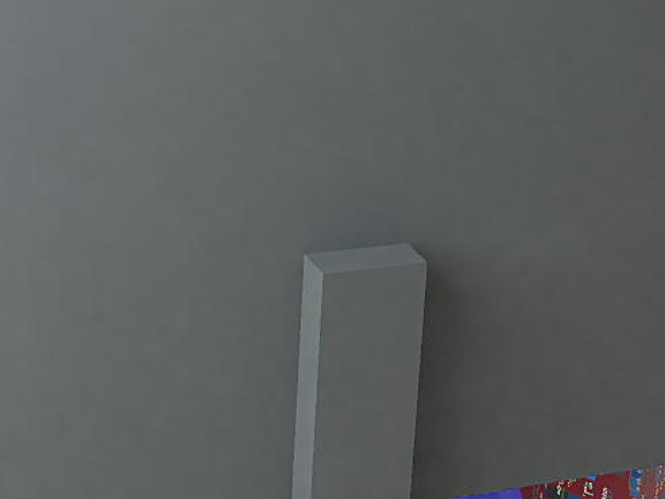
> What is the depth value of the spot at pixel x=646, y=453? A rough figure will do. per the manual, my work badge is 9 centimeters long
about 128 centimeters
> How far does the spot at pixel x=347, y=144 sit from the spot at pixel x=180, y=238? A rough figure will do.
about 9 centimeters
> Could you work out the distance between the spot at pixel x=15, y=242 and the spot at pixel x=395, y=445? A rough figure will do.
about 23 centimeters
